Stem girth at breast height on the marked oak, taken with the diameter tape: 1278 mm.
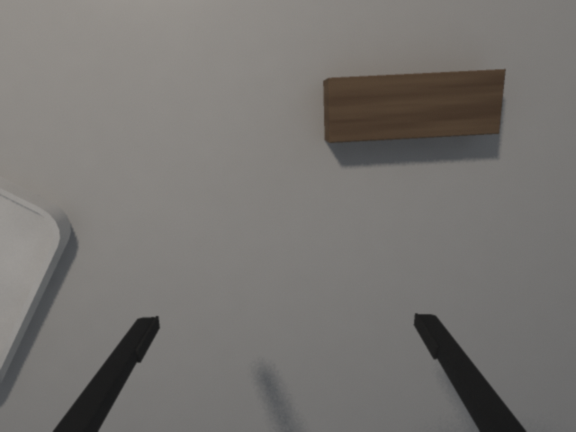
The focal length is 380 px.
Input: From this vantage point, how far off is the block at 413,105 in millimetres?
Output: 186 mm
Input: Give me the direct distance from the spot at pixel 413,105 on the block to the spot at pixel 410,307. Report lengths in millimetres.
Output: 126 mm
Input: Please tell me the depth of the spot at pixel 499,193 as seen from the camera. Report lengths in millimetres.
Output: 221 mm
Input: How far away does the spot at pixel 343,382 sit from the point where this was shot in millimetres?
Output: 253 mm
